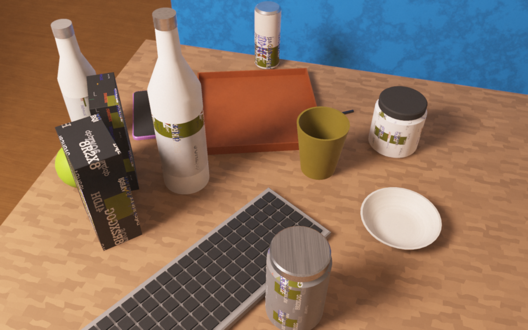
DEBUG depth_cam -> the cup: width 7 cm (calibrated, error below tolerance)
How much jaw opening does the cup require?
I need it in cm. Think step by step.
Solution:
Real size = 7.0 cm (as stated)
So the width is 7.0 cm.
